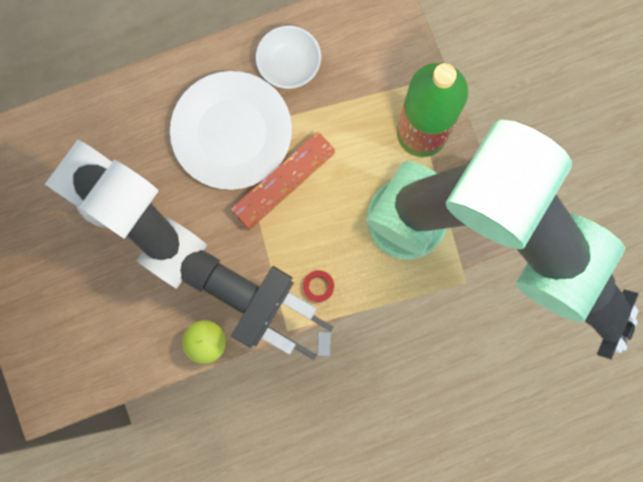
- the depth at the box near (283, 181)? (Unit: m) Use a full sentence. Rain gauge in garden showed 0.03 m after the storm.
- The z-distance from the camera to the box near (283, 181) is 1.58 m.
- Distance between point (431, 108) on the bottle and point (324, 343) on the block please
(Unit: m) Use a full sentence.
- The direct distance between point (431, 108) on the bottle and point (324, 343) on the block works out to 0.39 m.
